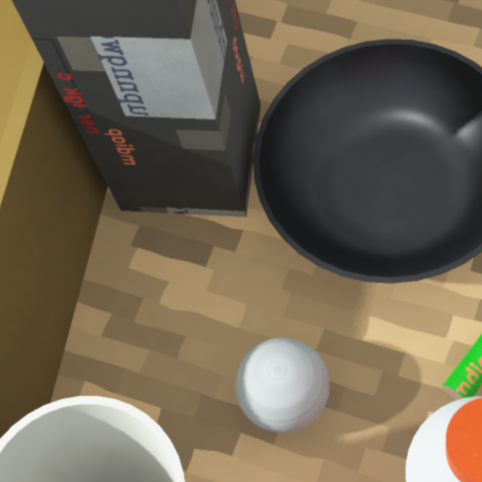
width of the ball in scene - 4.1 cm.
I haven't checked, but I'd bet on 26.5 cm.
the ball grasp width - 4.1 cm.
